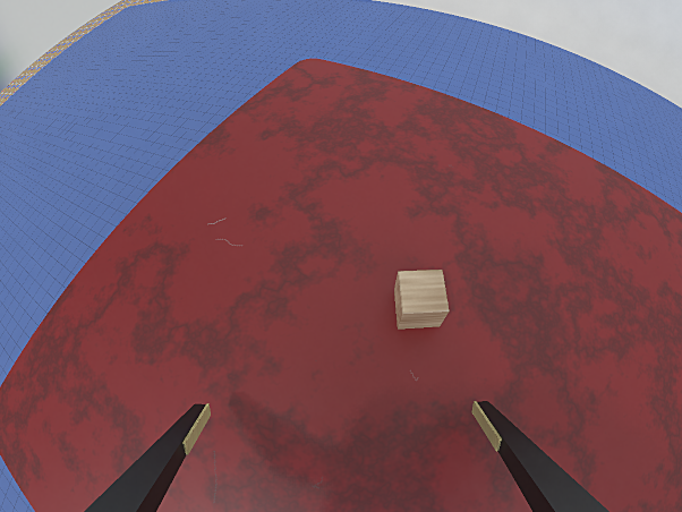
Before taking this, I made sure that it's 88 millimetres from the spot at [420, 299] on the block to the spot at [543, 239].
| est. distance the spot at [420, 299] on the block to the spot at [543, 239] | 88 millimetres. |
